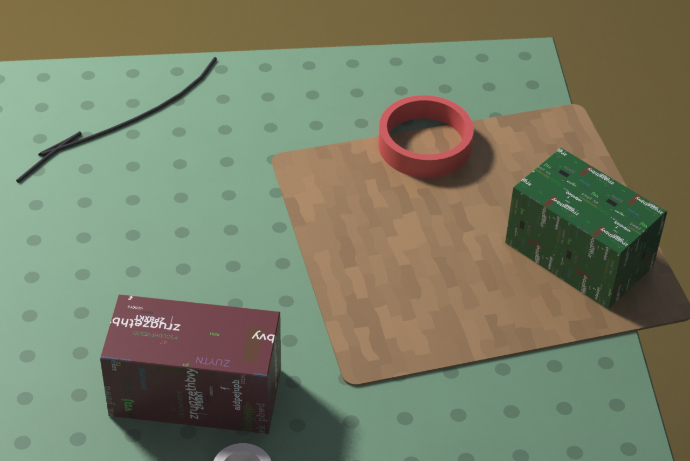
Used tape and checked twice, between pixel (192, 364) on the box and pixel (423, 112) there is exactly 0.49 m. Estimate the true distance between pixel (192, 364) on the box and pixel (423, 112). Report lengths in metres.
0.49 m
